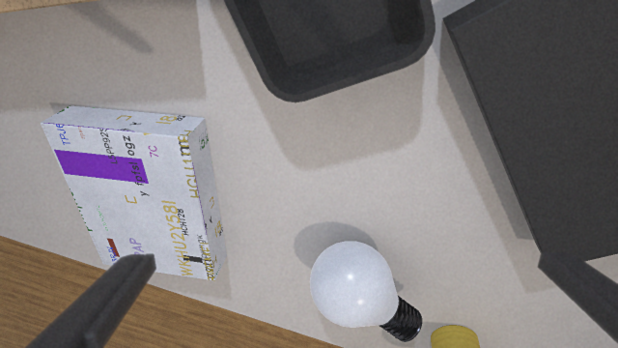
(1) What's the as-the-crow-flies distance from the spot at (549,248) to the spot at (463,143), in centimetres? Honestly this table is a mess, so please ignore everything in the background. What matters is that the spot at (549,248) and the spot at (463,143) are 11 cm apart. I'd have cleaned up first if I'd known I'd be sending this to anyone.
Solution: 11
